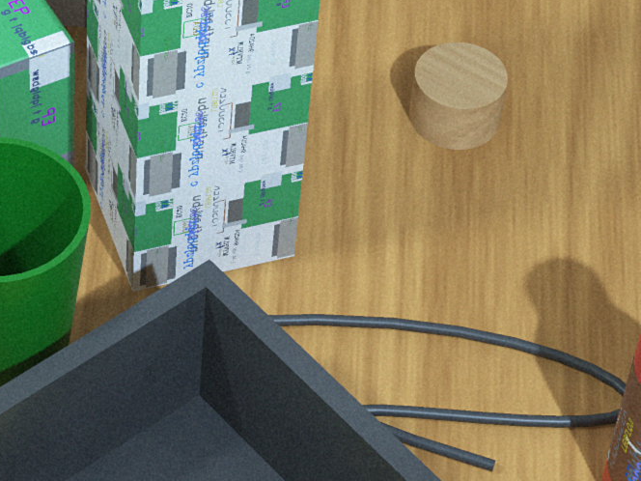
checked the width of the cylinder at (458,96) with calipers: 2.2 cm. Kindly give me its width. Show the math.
Real span = 2.2 cm, as given
There's nothing to calculate: the width is 2.2 cm.
